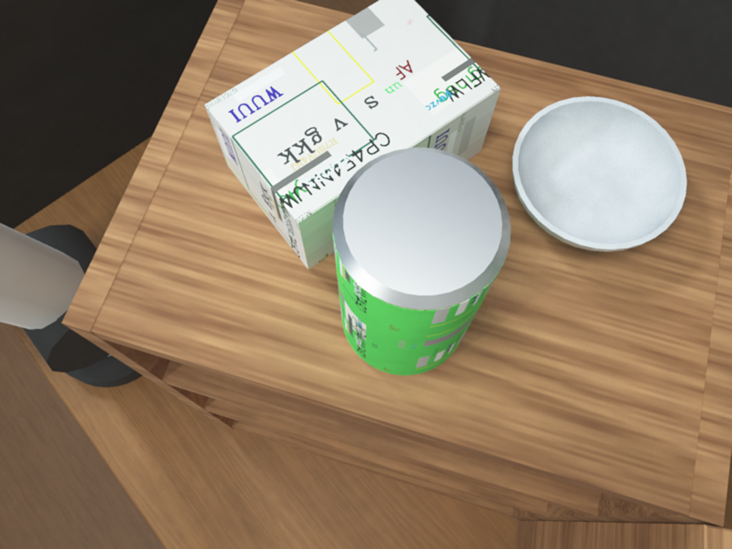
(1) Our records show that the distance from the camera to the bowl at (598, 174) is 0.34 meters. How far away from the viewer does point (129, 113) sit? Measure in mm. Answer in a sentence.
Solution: Along the camera's viewing axis, point (129, 113) is 948 millimetres out.
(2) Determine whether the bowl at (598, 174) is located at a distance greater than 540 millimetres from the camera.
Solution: no
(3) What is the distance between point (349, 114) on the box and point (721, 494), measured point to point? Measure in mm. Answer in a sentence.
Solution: In the real scene, point (349, 114) on the box and point (721, 494) are separated by 236 millimetres, point to point.
